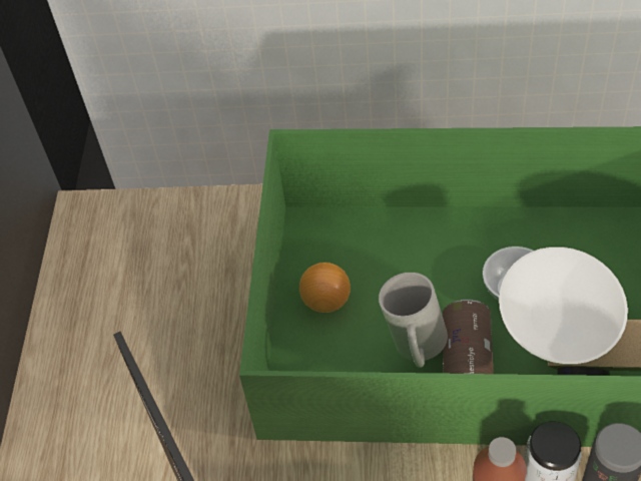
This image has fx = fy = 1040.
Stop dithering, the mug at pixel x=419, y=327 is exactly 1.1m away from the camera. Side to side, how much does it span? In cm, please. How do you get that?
Distance from the camera = 110.0 cm (your figure)
Endpoints: (389, 327), (440, 310)
Size in pixels = sqrt((440 - 389)**2 + (327 - 310)**2) = 54 px
Real size = distance from the camera * size in pixels / focal length = 110.0 * 54 / 1040 = 5.7 cm
